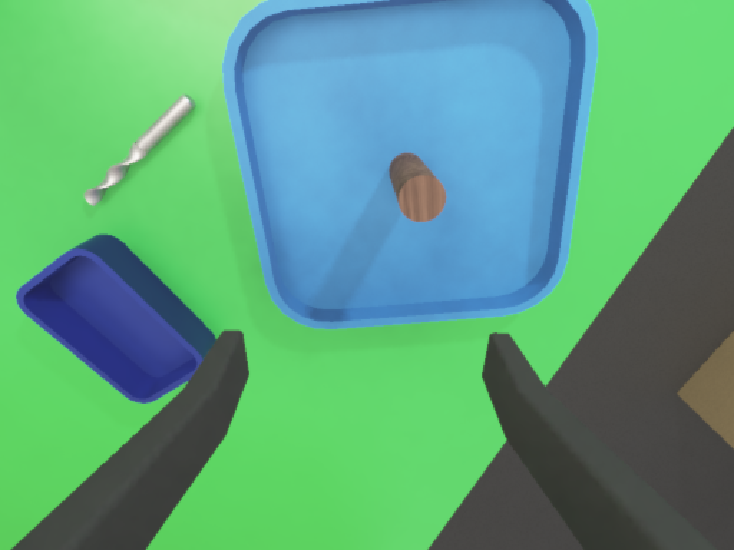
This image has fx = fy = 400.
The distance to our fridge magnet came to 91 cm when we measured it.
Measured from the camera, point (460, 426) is 40 cm away.
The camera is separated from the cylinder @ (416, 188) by 21 cm.
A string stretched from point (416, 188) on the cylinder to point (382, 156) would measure 8 cm.
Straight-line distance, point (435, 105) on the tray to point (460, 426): 30 cm.
